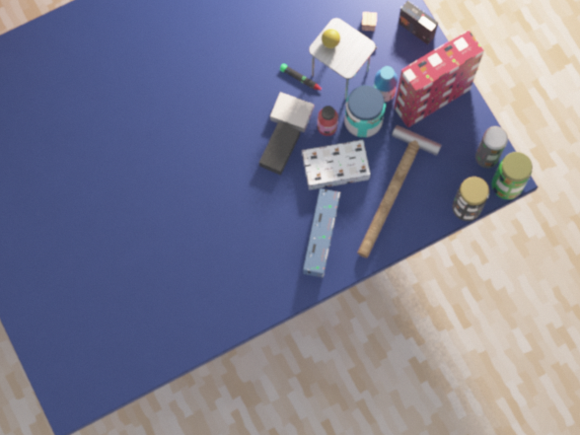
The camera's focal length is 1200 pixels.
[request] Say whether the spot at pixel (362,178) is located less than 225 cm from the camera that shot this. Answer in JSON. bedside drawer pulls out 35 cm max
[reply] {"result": false}
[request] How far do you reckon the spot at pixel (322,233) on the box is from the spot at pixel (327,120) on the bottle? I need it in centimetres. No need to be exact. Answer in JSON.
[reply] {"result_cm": 25}
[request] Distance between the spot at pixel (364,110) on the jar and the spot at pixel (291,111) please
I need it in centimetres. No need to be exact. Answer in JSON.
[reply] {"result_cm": 18}
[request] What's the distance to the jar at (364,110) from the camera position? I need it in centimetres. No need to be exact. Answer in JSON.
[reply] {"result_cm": 262}
